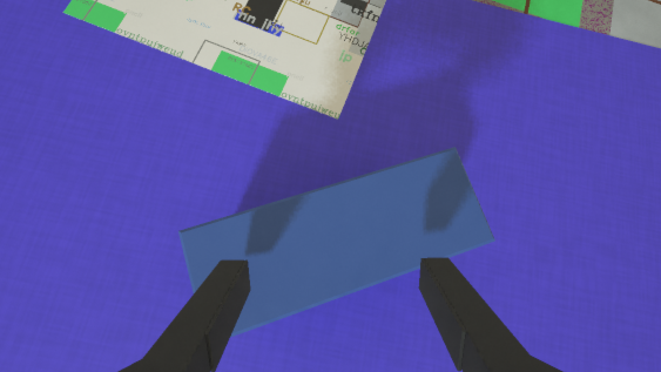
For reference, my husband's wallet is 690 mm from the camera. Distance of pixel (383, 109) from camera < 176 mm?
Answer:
No
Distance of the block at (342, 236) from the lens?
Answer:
About 133 mm
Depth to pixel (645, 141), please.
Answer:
About 246 mm
